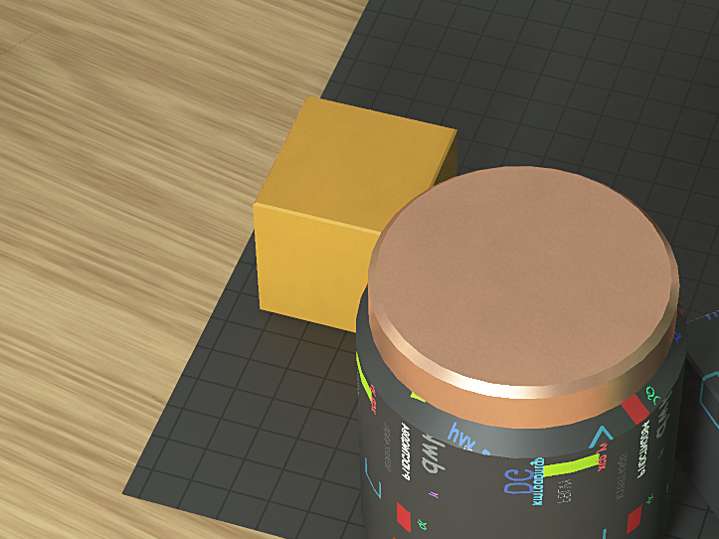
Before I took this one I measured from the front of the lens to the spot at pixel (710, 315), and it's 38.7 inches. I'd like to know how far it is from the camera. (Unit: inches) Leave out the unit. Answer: 38.7
